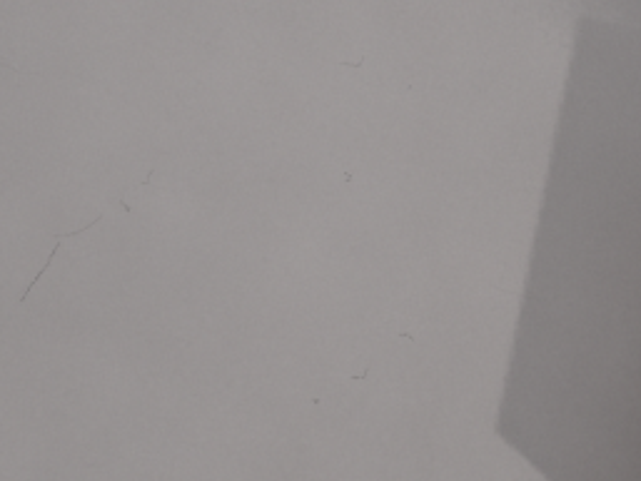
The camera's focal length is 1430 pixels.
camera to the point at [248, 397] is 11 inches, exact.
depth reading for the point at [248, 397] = 11 inches
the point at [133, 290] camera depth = 11 inches
